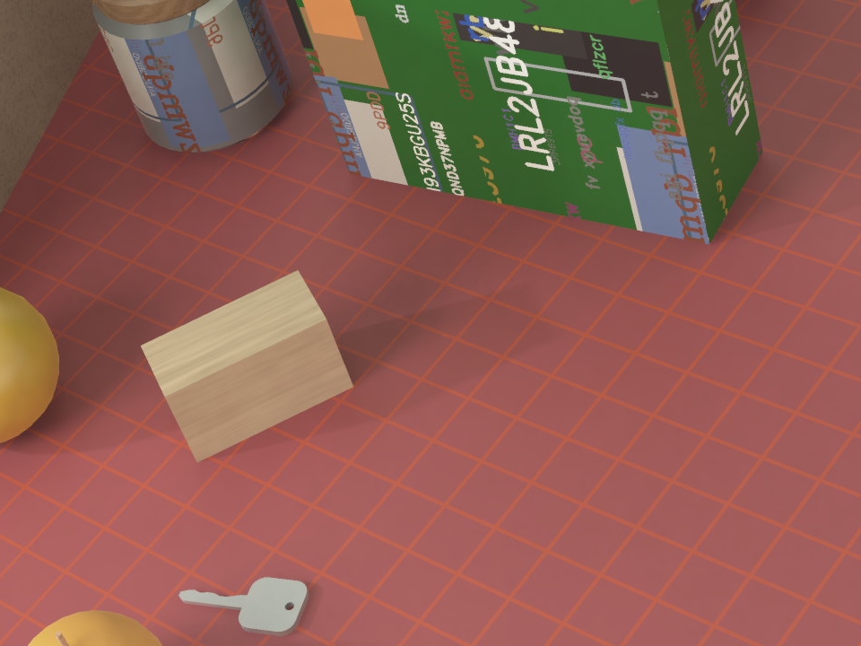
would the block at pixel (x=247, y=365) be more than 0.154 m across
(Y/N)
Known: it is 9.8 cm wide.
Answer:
N
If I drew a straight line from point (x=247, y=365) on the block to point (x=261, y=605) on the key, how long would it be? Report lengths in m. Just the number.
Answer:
0.138
